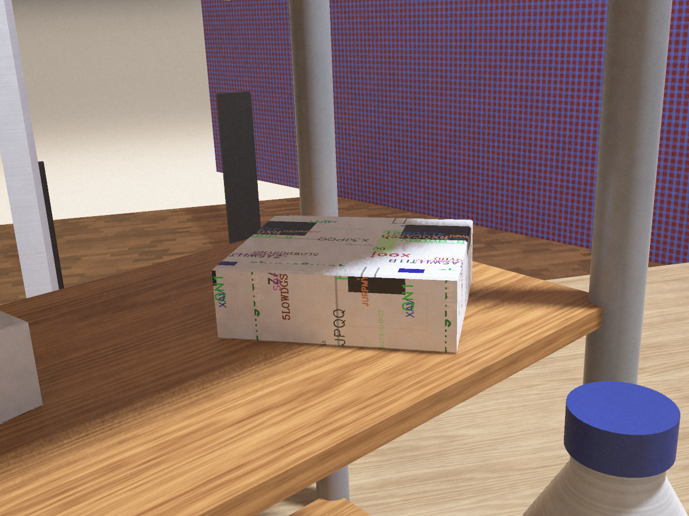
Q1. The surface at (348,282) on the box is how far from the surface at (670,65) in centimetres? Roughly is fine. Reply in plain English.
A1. approx 336 centimeters

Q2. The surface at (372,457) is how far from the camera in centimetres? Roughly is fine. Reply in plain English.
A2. I'd estimate 55 centimeters.

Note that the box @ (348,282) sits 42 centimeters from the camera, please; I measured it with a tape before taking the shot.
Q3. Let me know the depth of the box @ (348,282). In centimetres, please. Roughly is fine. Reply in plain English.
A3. 42 centimeters from the camera.

